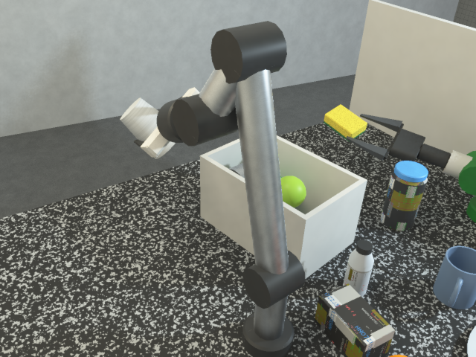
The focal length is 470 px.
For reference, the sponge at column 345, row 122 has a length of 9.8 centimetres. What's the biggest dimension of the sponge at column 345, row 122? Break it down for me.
Actual span = 9.8 cm, as given
Answer: 9.8 cm
